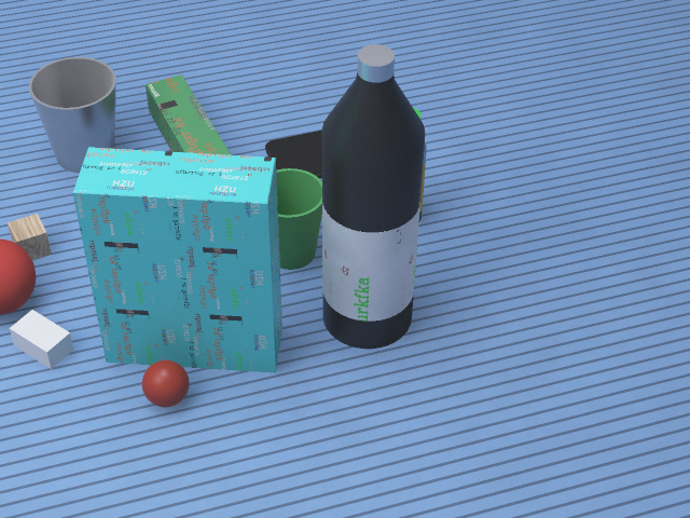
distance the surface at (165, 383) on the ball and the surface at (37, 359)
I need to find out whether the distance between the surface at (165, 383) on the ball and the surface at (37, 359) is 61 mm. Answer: Straight line: 148 mm.
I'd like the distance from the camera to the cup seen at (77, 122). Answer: The camera is 1295 mm from the cup seen at (77, 122).
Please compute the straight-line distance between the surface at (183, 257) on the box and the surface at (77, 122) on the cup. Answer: ~311 mm
